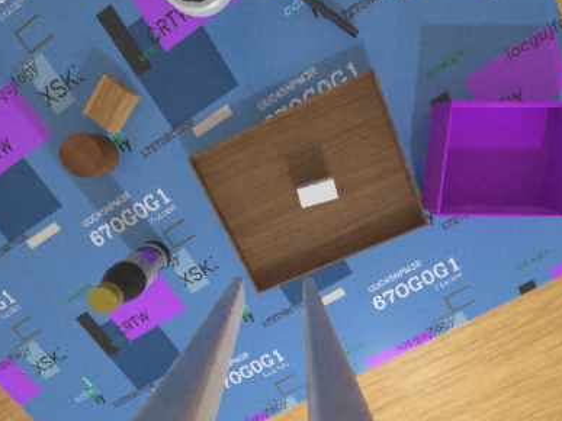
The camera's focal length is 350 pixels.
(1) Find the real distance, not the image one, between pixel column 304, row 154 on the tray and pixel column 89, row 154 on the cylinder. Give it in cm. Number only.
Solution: 25.1
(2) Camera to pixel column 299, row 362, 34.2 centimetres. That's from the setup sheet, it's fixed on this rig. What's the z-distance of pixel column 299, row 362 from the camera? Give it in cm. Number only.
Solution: 34.2
